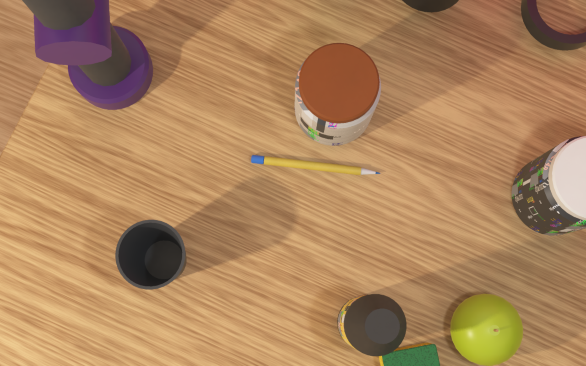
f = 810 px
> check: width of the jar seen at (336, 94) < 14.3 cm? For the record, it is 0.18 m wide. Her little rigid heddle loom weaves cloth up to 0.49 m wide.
No.
